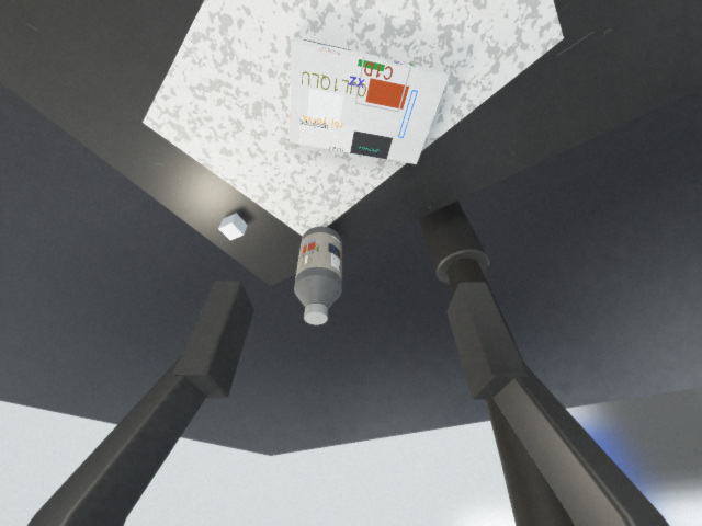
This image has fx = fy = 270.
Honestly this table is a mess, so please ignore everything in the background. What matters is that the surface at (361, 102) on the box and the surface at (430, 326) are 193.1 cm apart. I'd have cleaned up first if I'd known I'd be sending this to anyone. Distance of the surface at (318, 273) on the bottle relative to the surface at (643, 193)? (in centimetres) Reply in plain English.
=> The distance from the surface at (318, 273) on the bottle to the surface at (643, 193) is 165.3 centimetres.
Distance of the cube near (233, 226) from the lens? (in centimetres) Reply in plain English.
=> Seen from the camera, the cube near (233, 226) lies at a depth of 41.7 centimetres.
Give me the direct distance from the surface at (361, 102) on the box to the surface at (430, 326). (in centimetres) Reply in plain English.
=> A straight line from the surface at (361, 102) on the box to the surface at (430, 326) would be 193.1 centimetres long.
